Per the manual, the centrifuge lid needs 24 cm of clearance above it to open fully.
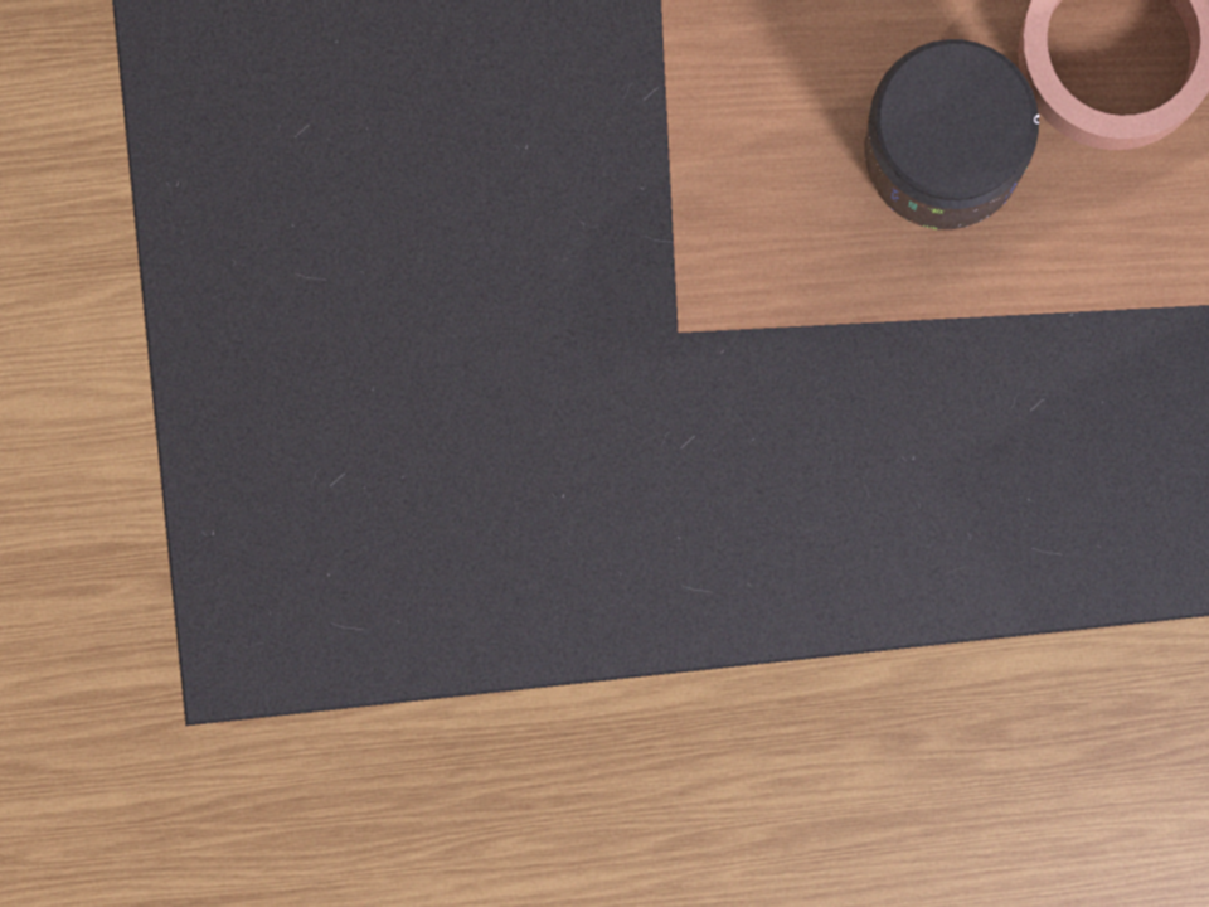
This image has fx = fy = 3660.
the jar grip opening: 8 cm
